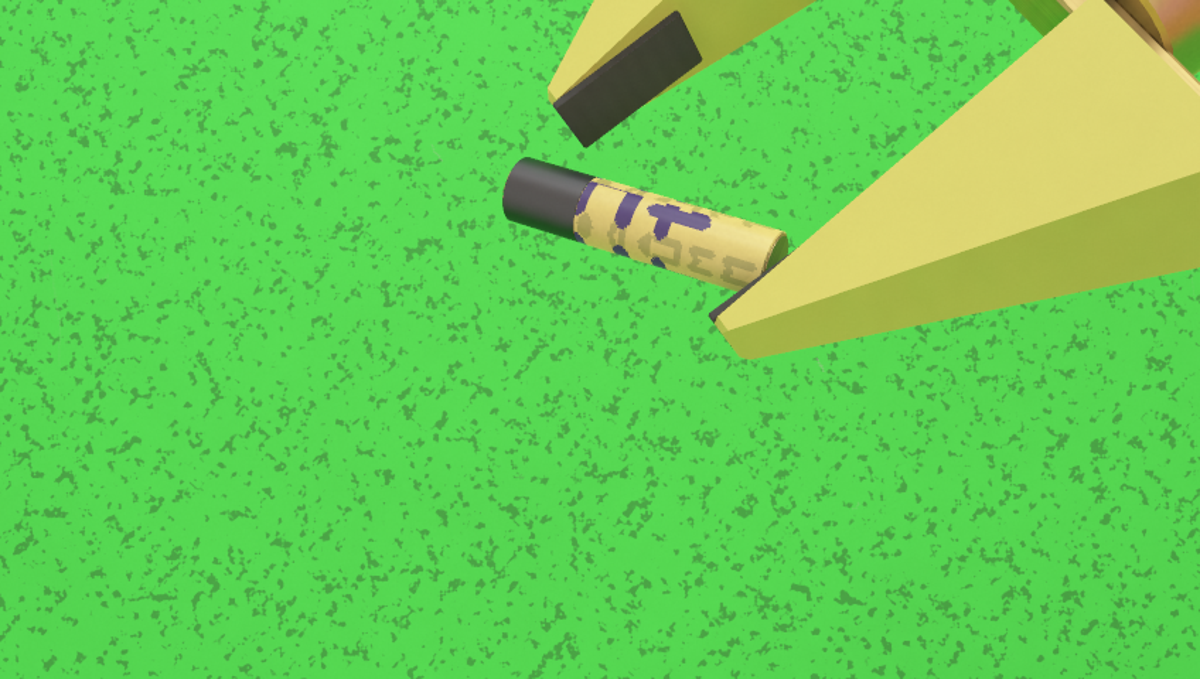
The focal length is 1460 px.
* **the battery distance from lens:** 22 cm.
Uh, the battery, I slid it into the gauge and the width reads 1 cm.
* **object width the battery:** 1 cm.
